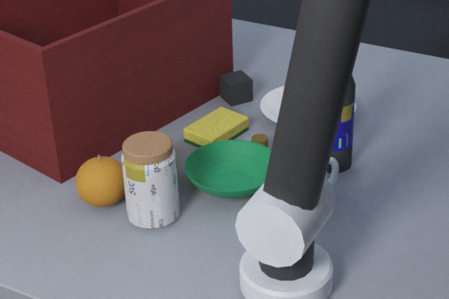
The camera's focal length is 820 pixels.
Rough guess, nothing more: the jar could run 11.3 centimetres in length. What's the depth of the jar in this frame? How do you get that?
True size ≈ 13.5 cm
Endpoints: (145, 131), (155, 228)
Apparent size = √((155 - 145)² + (228 - 131)²) = 98 px
Depth = focal length · true size / apparent size = 820 · 13.5 / 98 = 113.0 cm
